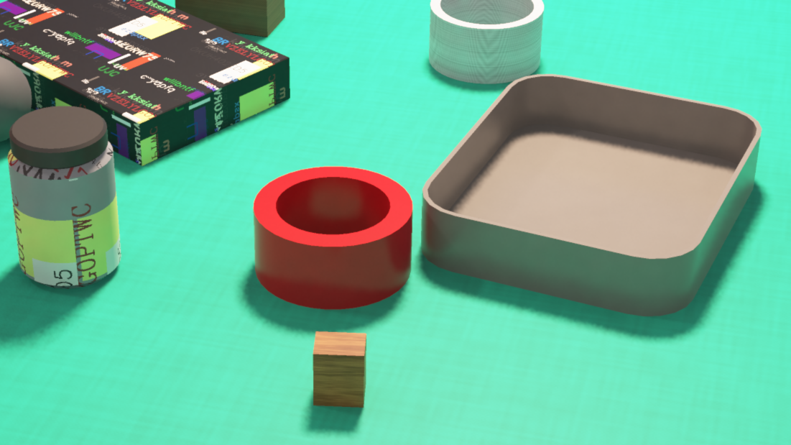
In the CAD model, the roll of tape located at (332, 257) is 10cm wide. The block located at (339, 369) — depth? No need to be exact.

roughly 104cm

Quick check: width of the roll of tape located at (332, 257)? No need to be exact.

10cm

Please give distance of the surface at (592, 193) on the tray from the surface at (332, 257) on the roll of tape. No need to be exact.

roughly 23cm

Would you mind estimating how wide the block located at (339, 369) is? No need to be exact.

roughly 3cm

